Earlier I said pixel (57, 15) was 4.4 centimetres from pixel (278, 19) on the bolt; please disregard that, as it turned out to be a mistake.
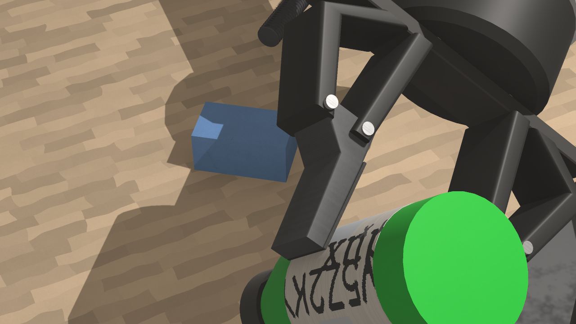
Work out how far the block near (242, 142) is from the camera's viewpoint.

64.7 centimetres

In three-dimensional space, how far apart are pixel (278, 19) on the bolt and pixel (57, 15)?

16 centimetres

